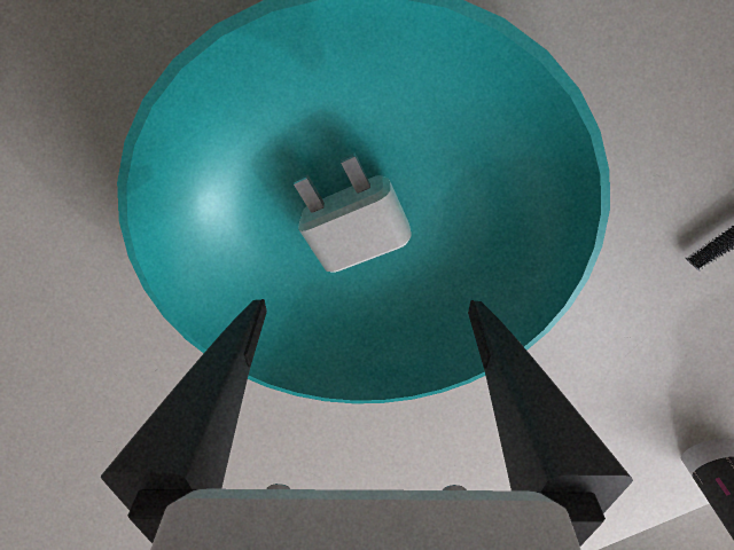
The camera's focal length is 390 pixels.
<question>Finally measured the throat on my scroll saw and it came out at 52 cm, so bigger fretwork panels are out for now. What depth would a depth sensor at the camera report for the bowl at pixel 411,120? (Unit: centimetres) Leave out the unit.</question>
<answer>16</answer>
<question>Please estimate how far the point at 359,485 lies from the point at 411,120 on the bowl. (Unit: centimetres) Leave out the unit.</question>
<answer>33</answer>
